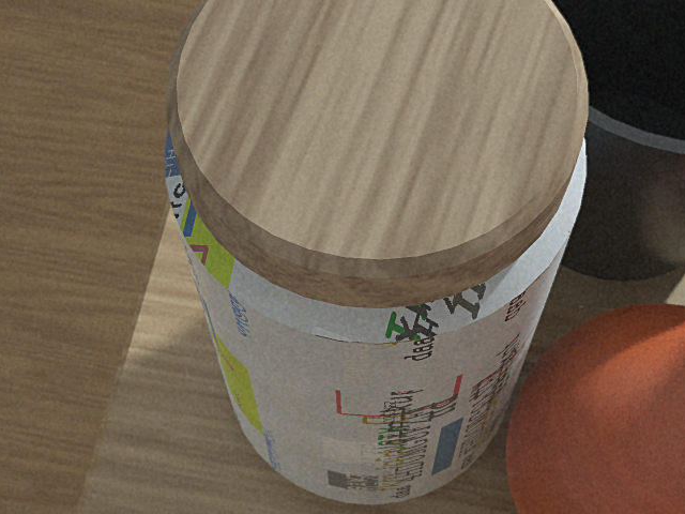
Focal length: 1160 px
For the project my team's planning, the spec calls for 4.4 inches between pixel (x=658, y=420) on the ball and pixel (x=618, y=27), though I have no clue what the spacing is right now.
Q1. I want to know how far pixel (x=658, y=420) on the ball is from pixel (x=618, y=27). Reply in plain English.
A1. Approximately 5 inches.

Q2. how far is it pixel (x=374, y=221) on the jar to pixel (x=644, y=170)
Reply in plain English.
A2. My estimate is 3.5 inches.

